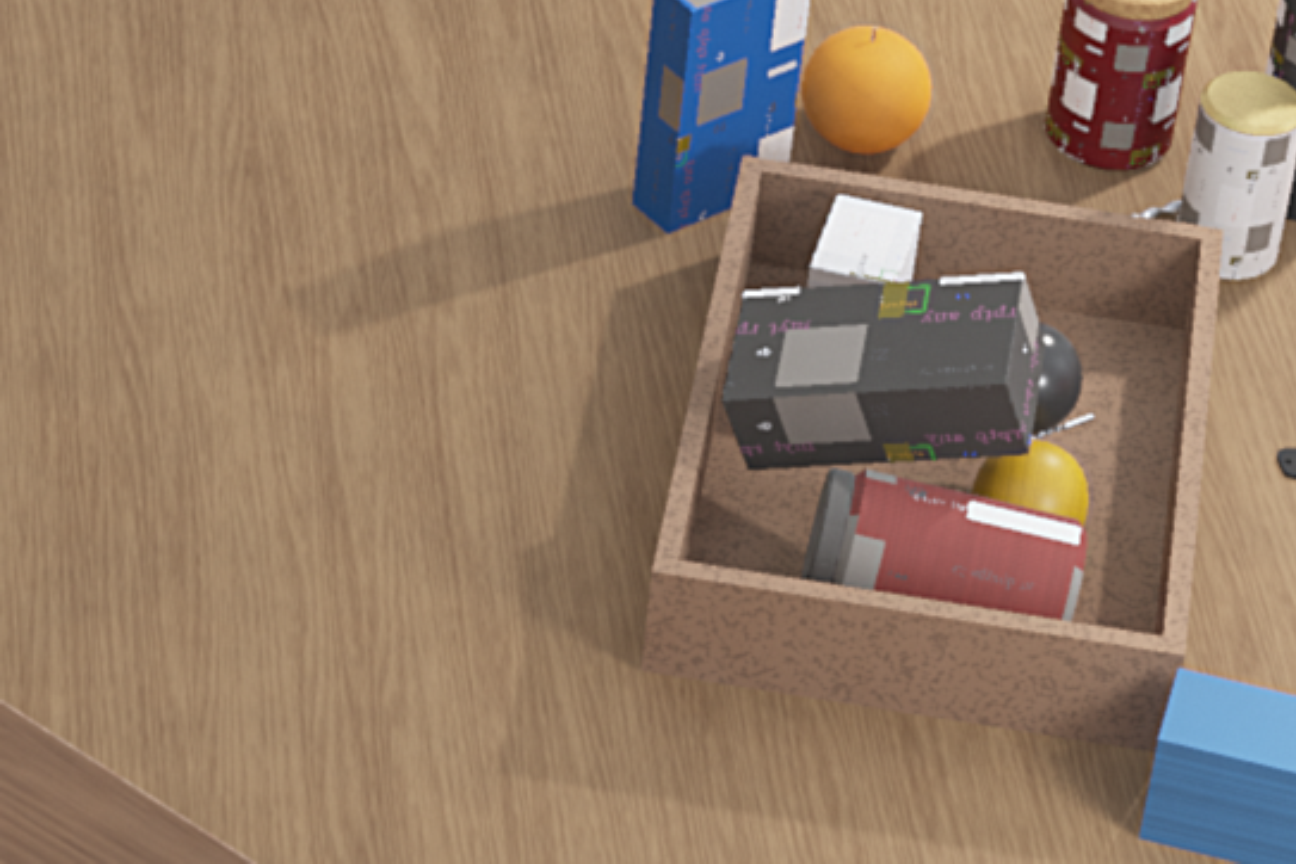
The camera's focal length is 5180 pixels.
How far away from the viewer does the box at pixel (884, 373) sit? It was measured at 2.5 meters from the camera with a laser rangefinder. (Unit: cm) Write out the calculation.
Depth = 250.0 cm, as given
There's nothing to calculate: the depth is 250.0 cm.
